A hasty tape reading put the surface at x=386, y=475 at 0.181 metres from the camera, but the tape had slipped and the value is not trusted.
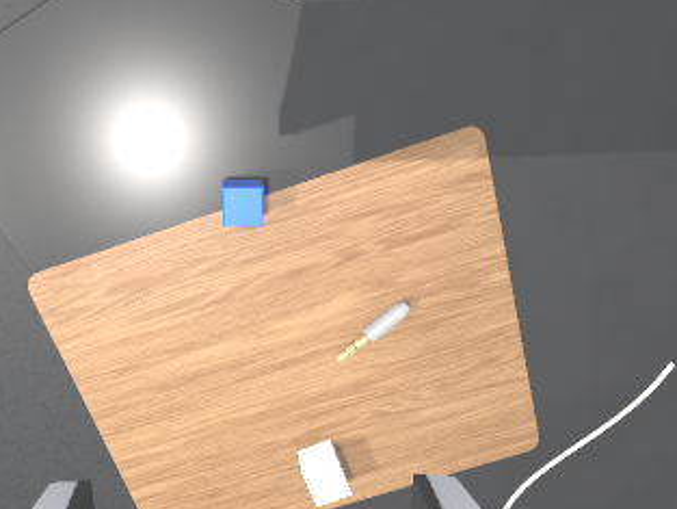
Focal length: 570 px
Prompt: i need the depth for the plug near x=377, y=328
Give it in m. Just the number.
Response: 0.444

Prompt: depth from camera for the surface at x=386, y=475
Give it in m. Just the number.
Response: 0.504

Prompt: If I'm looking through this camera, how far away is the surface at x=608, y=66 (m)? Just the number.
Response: 0.431

